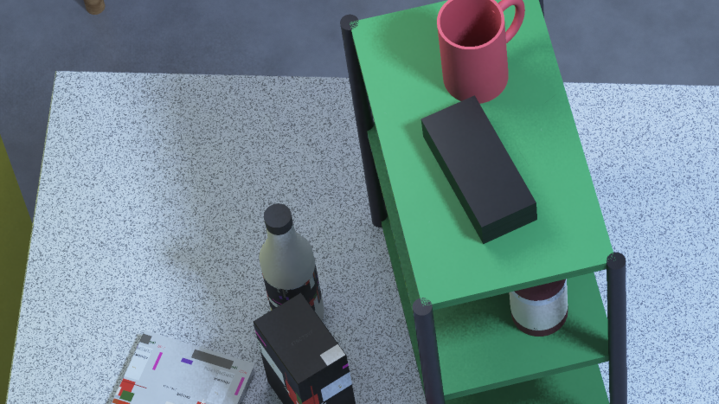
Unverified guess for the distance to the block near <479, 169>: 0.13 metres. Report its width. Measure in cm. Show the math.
Distance from the camera ≈ 303.5 cm
Endpoints: (451, 185), (507, 153)
Span in the image = √((507 - 451)² + (185 - 153)²) = 64 px
Focal length ≈ 3020 px
Physical span = distance from the camera × span in the image / focal length = 303.5 × 64 / 3020 = 6.4 cm
